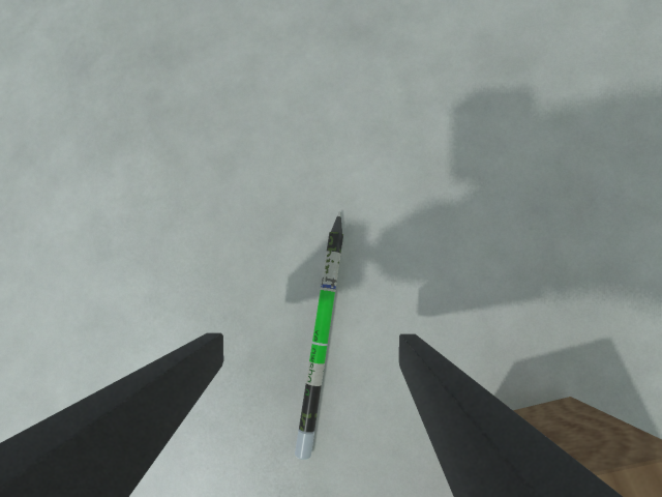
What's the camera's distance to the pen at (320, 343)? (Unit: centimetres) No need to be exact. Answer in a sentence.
Seen from the camera, the pen at (320, 343) lies at a depth of 18 cm.
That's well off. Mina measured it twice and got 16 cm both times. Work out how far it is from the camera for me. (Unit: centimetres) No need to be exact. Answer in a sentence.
The pen at (320, 343) is at a depth of 16 cm.
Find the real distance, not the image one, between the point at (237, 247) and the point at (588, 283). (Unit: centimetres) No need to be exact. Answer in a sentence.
Measured in 3D, the distance from the point at (237, 247) to the point at (588, 283) is 18 cm.
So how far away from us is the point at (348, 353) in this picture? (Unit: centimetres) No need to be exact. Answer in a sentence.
Along the camera's viewing axis, the point at (348, 353) is 16 cm out.
